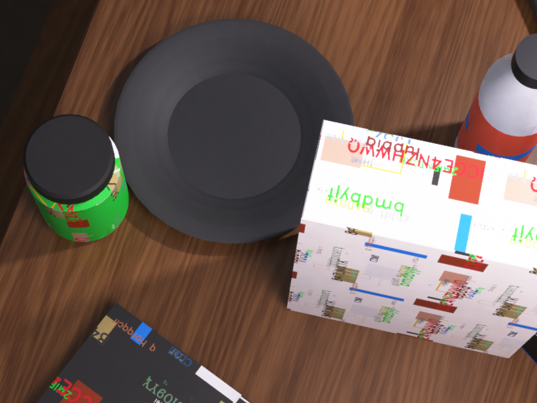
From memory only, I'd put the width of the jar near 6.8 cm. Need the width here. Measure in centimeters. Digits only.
6
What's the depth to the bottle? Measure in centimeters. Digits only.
76.9
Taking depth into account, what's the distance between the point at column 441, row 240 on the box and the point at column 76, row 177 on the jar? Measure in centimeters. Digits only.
24.7
